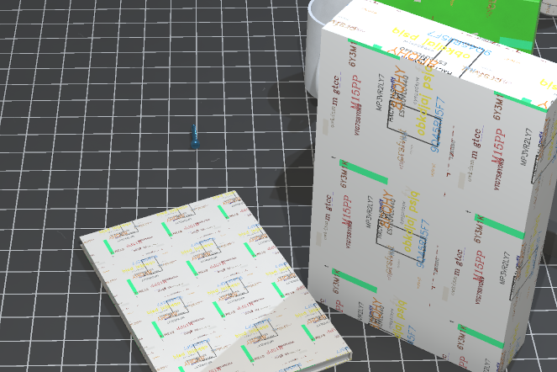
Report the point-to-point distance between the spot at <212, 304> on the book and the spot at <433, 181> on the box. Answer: The distance is about 25.5 centimeters.
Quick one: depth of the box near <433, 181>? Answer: Estimated at 113.2 centimeters.
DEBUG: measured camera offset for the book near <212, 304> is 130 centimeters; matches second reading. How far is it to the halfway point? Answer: Going by the figure you gave, it's 65 centimeters.
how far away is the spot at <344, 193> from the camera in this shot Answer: 122.3 centimeters from the camera.
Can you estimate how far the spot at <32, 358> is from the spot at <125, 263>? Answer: 13.8 centimeters
